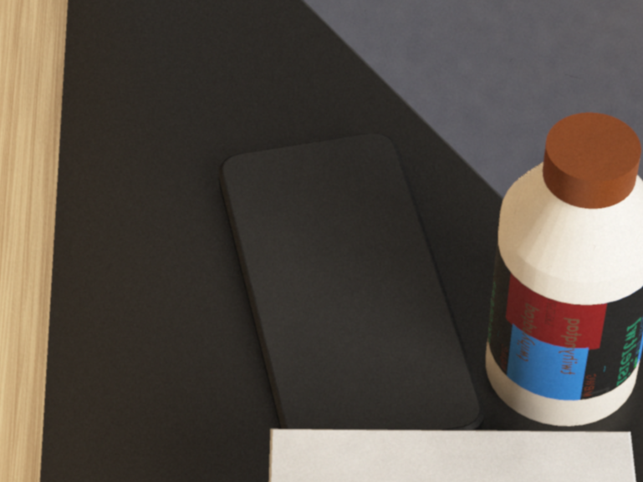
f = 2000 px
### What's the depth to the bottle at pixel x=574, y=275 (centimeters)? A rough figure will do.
Estimated at 64 centimetres.

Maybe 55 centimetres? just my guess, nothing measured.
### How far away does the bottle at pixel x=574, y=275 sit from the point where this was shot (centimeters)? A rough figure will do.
64 centimetres.

